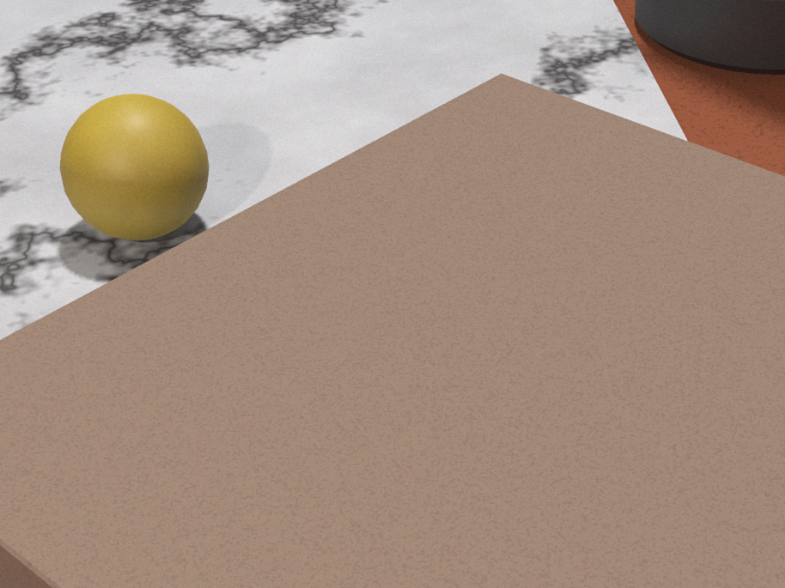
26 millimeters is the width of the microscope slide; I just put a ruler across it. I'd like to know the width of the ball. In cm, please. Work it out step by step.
Depth ≈ 41.7 cm
Edge pixels: (60, 166), (209, 166)
Span in pixels = 209 − 60 = 149 px
Focal length ≈ 1380 px
Real span = depth × span in pixels ÷ focal length = 41.7 × 149 ÷ 1380 = 4.5 cm
